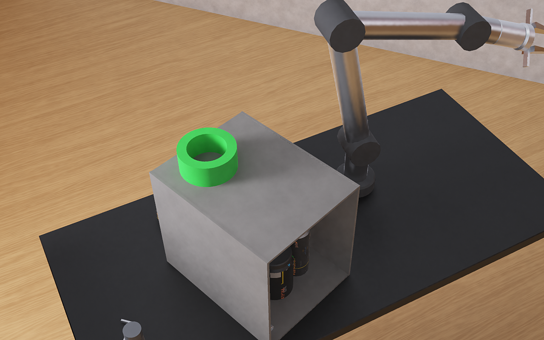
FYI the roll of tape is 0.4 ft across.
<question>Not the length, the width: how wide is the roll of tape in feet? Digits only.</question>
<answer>0.4</answer>
